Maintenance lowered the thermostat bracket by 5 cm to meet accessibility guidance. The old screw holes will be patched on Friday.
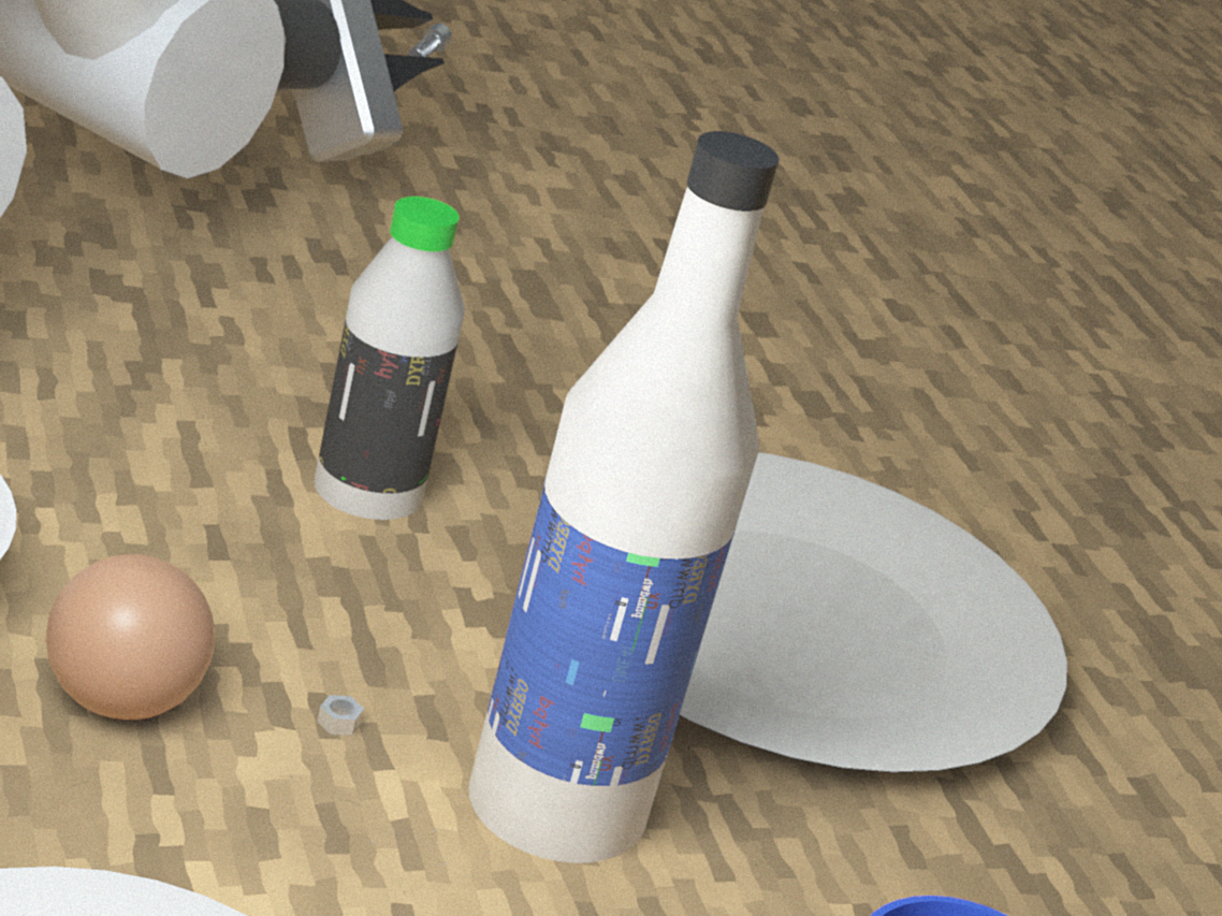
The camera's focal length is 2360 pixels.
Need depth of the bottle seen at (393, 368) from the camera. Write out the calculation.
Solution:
Actual size ≈ 5.2 cm
Edge pixels: (341, 346), (451, 368)
Size in the image = sqrt((451 - 341)^2 + (368 - 346)^2) = 112 px
Distance = focal length * actual size / size in the image = 2360 * 5.2 / 112 = 109.6 cm
